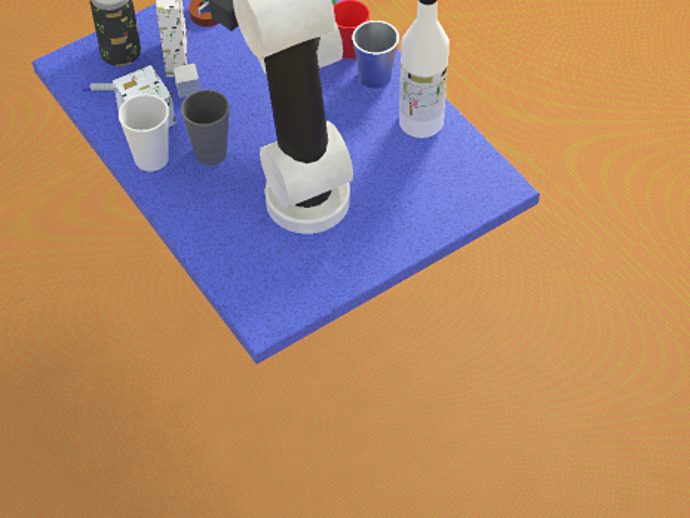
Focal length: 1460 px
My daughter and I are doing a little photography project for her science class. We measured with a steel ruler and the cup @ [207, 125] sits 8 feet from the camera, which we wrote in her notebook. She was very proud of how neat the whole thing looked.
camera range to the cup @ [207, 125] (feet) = 8
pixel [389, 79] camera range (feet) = 9
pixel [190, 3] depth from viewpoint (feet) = 9
